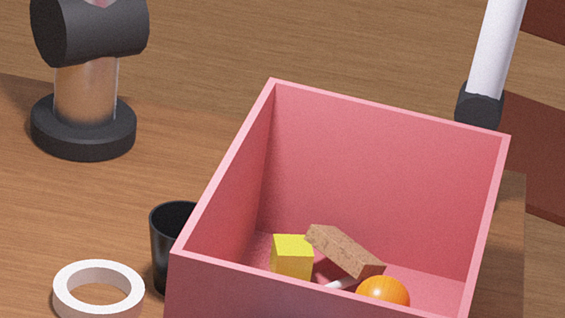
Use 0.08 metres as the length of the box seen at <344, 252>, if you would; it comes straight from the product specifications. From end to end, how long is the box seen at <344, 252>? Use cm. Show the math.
Actual size = 8.0 cm, as given
Answer: 8.0 cm
